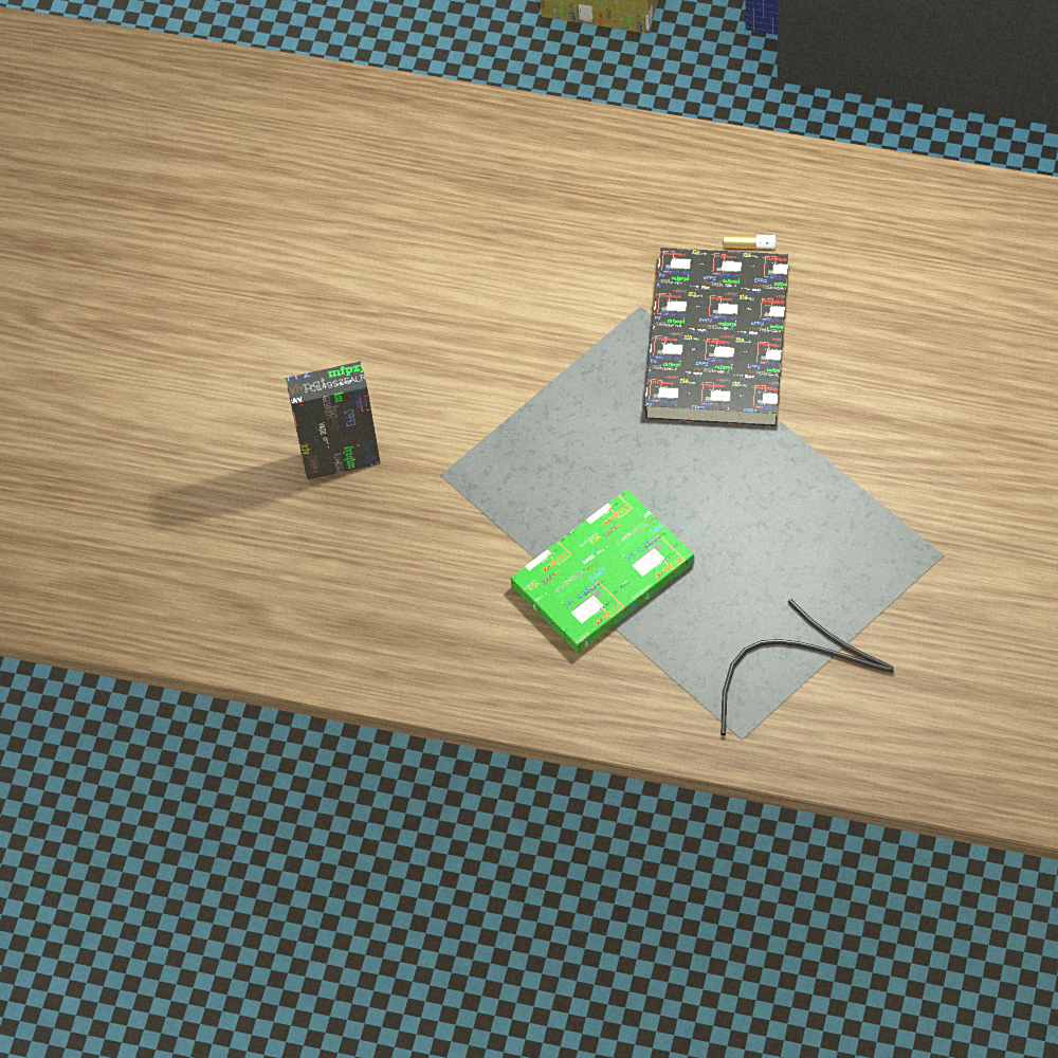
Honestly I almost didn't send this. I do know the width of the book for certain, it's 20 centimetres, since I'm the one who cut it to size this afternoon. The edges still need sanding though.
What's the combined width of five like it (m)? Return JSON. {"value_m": 1}
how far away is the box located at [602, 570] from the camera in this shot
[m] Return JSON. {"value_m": 5.13}
